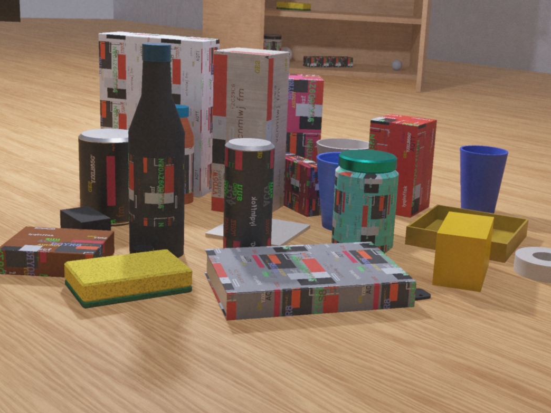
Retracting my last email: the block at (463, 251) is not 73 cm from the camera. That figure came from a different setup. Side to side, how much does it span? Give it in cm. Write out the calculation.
Depth ≈ 84.3 cm
Edges: (435, 248), (489, 254)
Apparent size = sqrt((489 - 435)^2 + (254 - 248)^2) = 54 px
Focal length ≈ 810 px
True size = depth * apparent size / focal length = 84.3 * 54 / 810 = 5.6 cm
